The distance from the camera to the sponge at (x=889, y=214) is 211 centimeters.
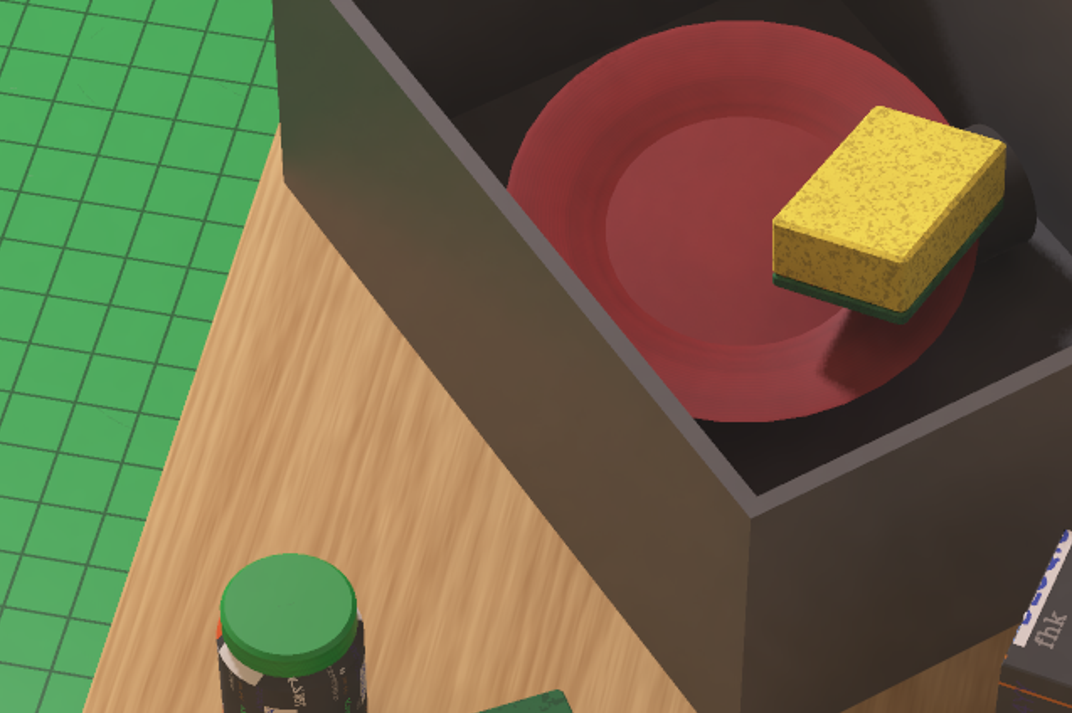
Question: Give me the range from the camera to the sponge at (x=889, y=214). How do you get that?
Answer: Depth ~ 211.0 cm (from the question)
No estimate is needed, so the answer is 211.0 cm.
